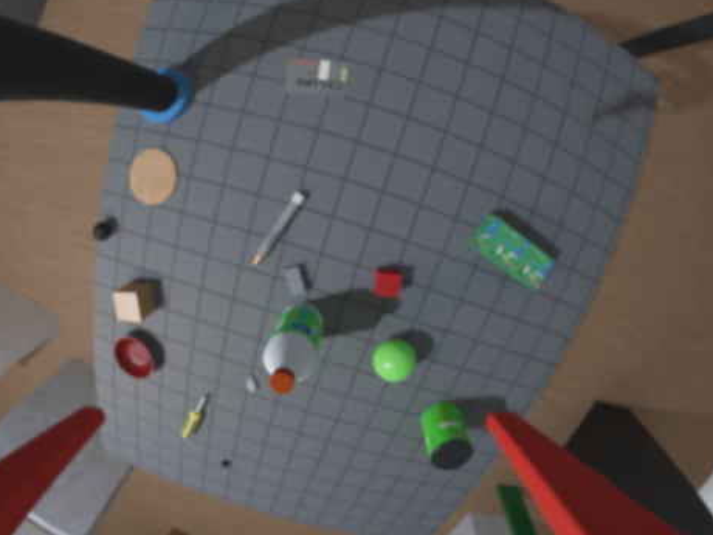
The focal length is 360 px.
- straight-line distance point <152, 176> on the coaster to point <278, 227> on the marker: 9 inches.
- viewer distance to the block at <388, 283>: 20.8 inches.
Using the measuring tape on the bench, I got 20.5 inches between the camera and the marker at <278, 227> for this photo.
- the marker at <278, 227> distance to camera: 20.5 inches.
